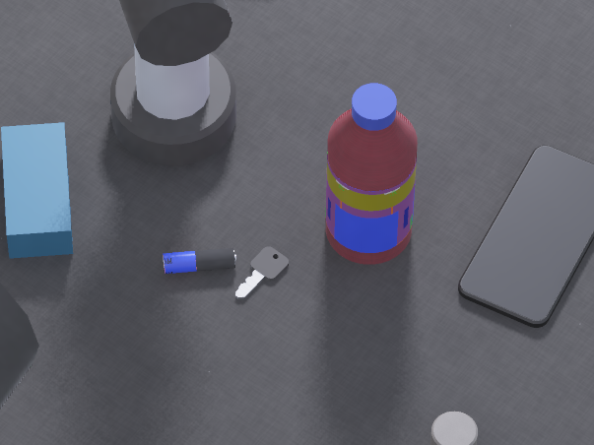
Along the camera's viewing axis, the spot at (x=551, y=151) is 2.5 metres out.
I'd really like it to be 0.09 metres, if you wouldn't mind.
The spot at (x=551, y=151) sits 2.5 metres from the camera.
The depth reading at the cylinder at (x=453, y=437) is 2.36 metres.
